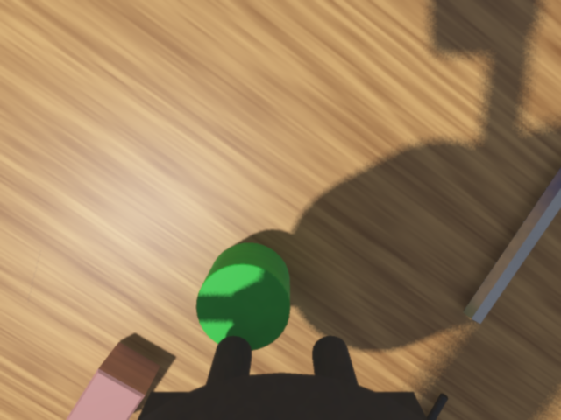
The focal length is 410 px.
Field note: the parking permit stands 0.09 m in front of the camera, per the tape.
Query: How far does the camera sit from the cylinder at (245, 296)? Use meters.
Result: 0.15
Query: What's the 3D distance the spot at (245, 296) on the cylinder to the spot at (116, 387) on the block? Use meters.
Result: 0.07
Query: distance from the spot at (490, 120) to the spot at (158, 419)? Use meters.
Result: 0.16
